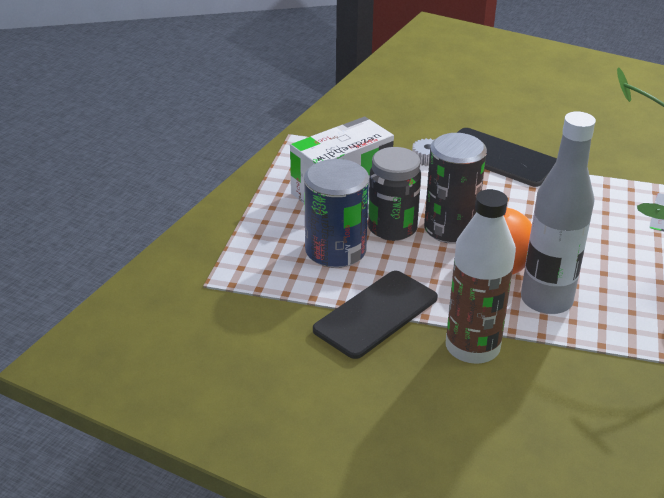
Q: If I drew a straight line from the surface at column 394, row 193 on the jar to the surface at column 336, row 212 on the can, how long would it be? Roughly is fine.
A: ~0.09 m.
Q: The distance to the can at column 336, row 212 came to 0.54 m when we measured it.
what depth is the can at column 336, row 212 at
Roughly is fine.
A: 0.54 m.
